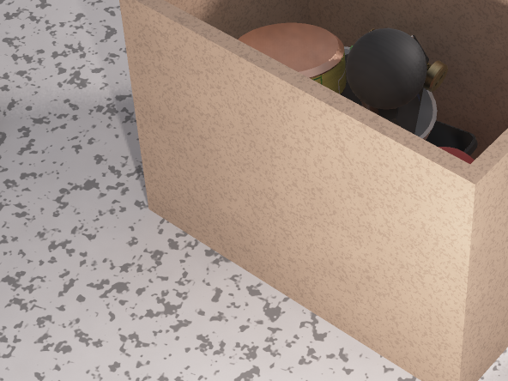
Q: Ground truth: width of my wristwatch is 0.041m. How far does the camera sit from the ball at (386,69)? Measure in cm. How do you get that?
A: True span ≈ 5.6 cm
Edges: (346, 69), (426, 69)
Span in the image = 426 - 346 = 80 px
Focal length ≈ 1440 px
Depth = focal length * true span / span in the image = 1440 * 5.6 / 80 = 100.8 cm
